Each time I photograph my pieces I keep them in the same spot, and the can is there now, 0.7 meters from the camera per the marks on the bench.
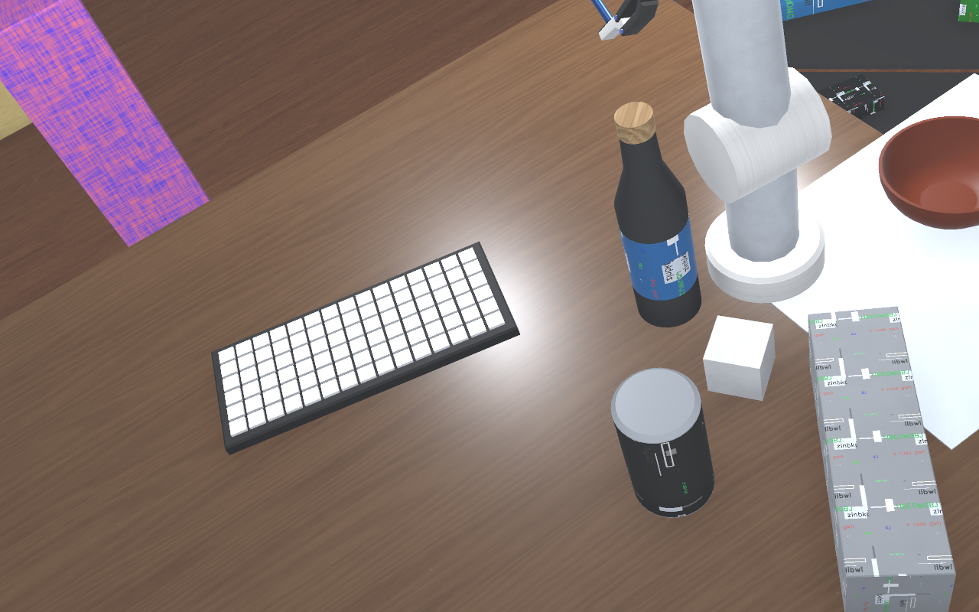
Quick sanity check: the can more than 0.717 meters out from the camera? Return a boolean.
False

